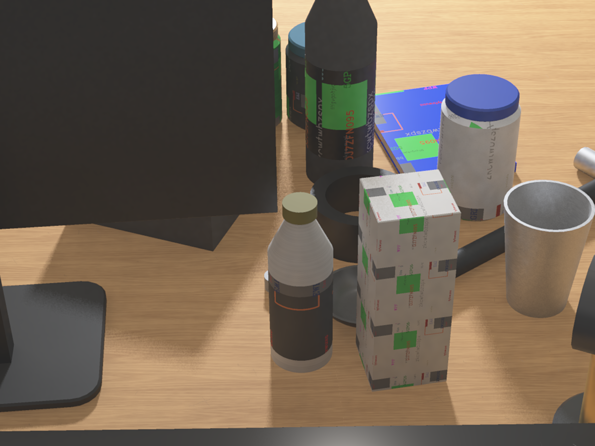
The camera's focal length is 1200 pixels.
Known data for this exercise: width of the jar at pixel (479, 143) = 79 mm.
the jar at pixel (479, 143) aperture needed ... 79 mm.
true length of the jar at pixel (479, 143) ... 154 mm.
